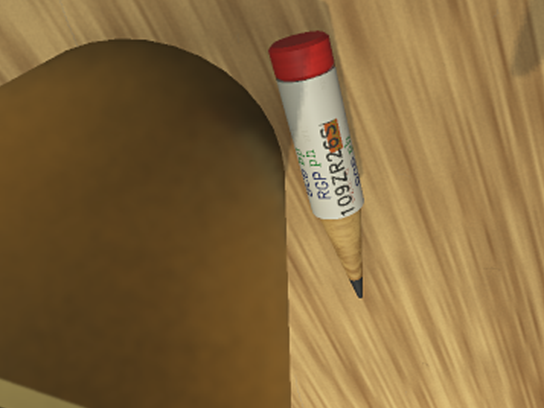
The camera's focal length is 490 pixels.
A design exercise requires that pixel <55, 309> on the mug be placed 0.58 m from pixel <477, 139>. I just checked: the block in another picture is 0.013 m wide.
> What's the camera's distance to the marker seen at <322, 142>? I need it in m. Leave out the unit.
0.128
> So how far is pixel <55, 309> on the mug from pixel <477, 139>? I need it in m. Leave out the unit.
0.131
